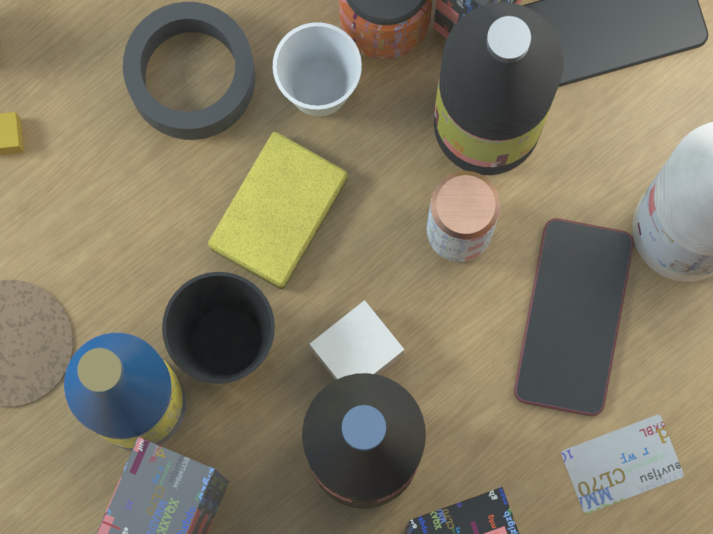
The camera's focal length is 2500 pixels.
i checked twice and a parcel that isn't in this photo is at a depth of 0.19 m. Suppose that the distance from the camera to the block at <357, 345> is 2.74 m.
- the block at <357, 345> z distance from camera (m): 2.74
